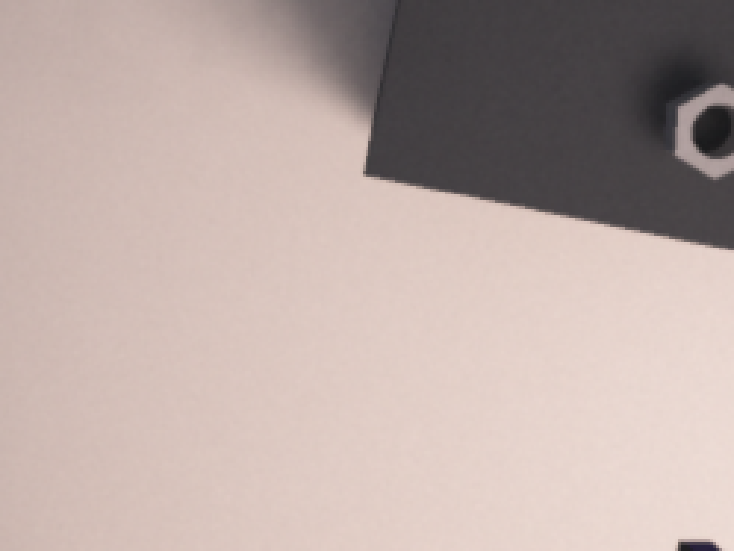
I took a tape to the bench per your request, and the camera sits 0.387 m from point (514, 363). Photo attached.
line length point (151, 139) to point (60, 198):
0.047 m
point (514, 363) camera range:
0.387 m
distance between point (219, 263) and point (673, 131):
0.205 m
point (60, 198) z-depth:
0.379 m
